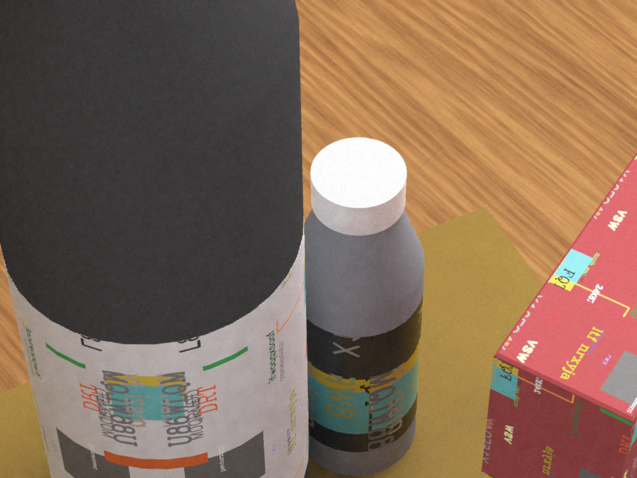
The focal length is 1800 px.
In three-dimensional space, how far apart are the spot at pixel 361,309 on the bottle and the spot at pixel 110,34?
About 0.18m.
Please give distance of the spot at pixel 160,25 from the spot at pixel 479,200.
About 1.14m.
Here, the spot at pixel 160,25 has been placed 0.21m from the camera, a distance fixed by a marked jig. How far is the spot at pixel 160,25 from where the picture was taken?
0.21m.
